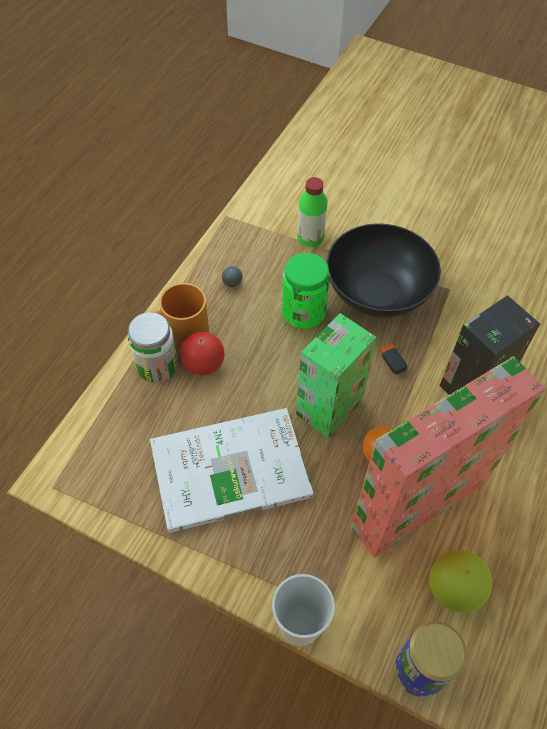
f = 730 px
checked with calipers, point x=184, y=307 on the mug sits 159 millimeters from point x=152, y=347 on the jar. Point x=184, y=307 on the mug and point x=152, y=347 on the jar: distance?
159 millimeters.
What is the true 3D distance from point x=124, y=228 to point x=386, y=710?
About 1634 millimeters.
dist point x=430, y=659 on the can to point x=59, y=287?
About 1773 millimeters.
